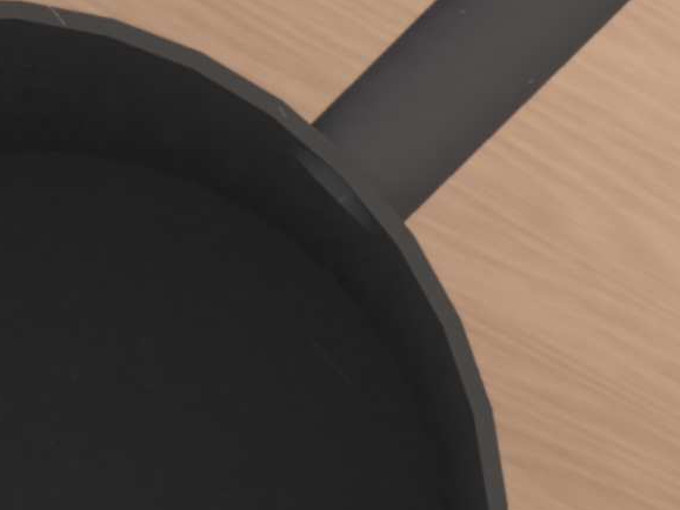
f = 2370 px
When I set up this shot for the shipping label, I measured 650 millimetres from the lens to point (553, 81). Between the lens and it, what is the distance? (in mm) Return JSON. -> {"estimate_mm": 650}
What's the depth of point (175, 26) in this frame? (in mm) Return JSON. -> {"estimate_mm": 653}
